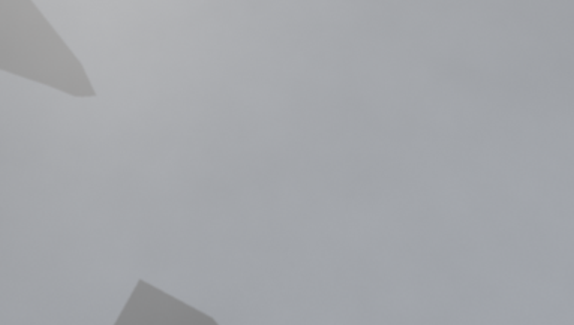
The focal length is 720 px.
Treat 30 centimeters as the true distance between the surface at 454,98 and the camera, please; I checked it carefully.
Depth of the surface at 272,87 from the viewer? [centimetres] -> Roughly 29.2 centimeters.
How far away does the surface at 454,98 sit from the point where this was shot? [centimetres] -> 30 centimeters.
